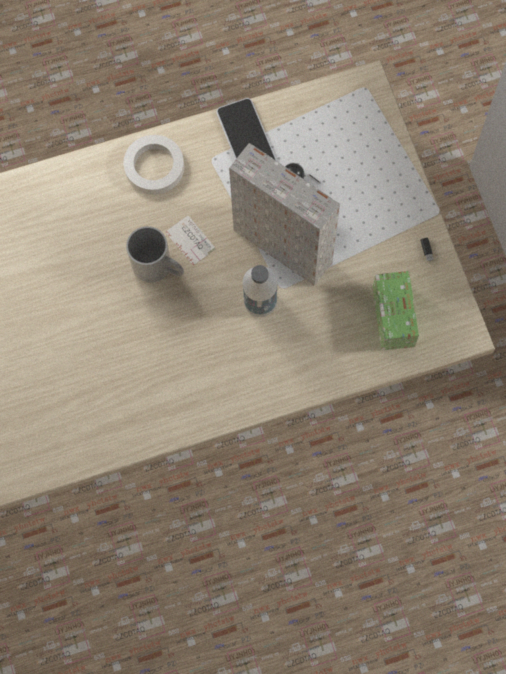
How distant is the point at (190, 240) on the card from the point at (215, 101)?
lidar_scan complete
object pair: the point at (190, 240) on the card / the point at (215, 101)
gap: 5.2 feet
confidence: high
5.2 feet
